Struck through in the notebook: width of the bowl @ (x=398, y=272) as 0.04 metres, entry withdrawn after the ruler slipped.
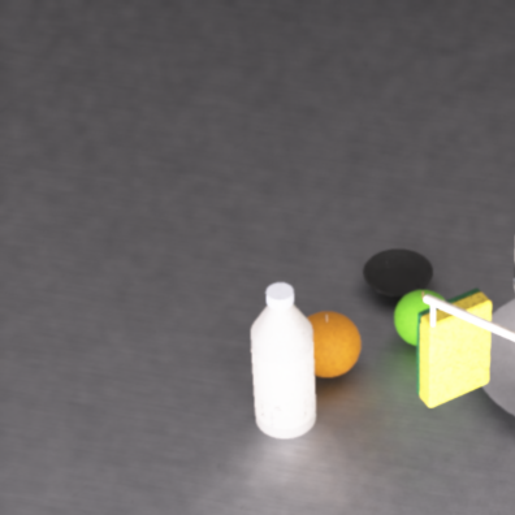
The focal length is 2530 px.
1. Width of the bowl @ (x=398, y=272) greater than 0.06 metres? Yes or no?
Yes.
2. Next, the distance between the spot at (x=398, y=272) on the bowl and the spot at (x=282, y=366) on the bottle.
Approximately 0.33 metres.
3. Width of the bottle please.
Approximately 0.07 metres.
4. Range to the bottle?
Approximately 2.81 metres.
